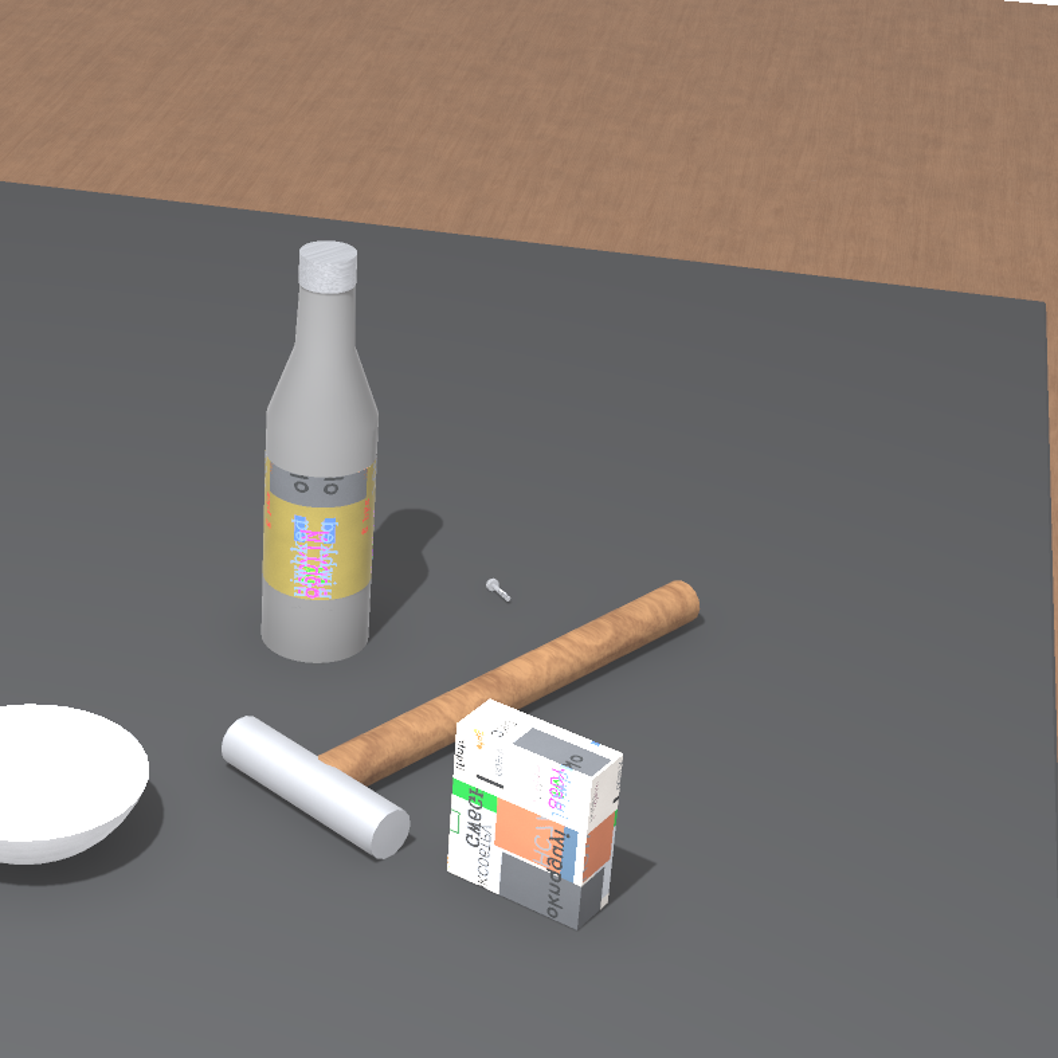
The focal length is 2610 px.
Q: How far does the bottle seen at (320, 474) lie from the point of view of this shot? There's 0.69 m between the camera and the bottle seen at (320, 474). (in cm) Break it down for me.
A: Distance ≈ 69.0 cm, as given
There's nothing to calculate: the depth is 69.0 cm.
